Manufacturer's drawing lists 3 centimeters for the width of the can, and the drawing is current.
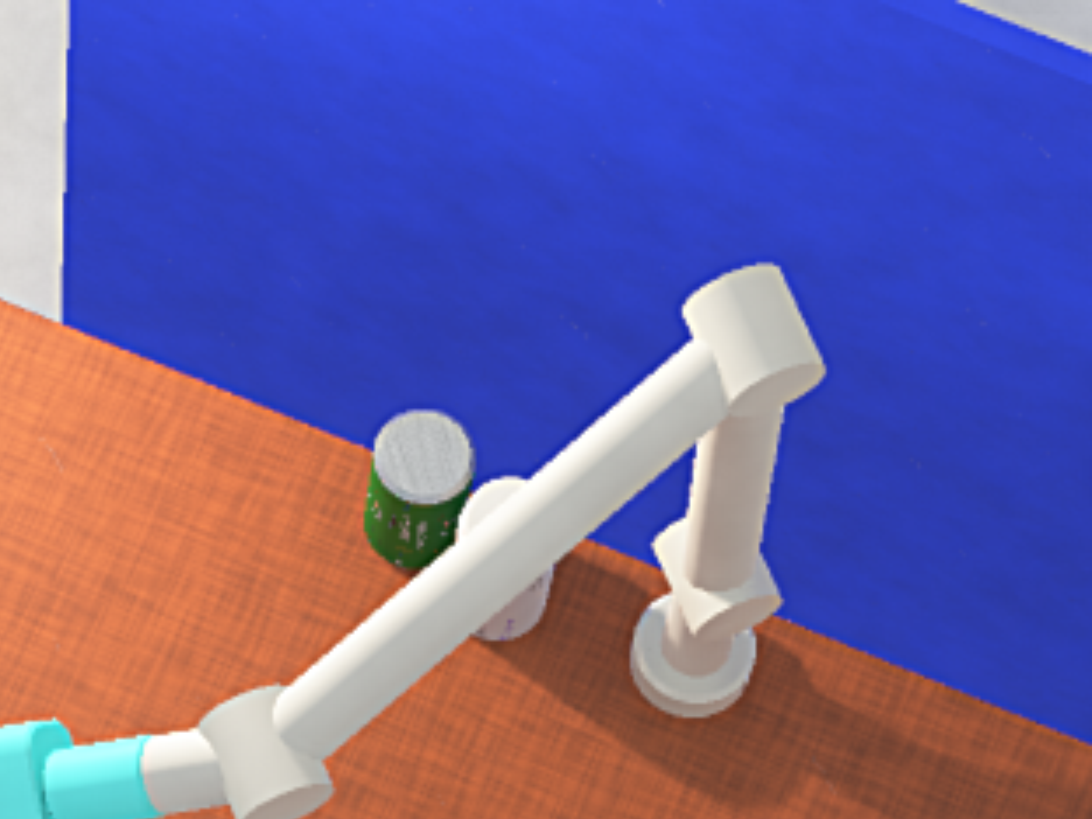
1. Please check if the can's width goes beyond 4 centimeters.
No.
